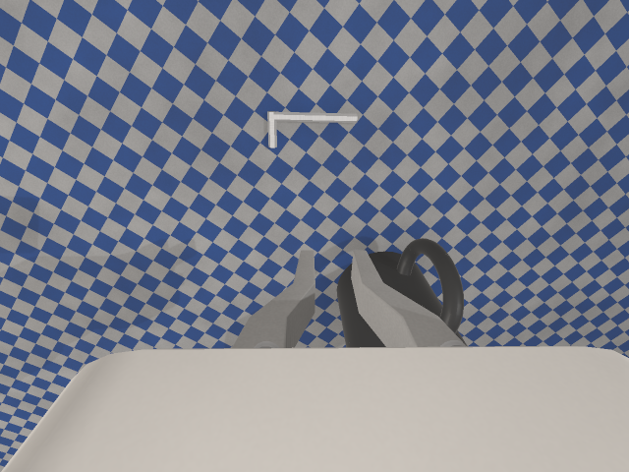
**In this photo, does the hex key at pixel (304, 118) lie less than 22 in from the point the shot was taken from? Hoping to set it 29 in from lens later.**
yes

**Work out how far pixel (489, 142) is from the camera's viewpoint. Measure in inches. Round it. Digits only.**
8

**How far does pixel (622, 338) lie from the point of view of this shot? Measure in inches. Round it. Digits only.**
12

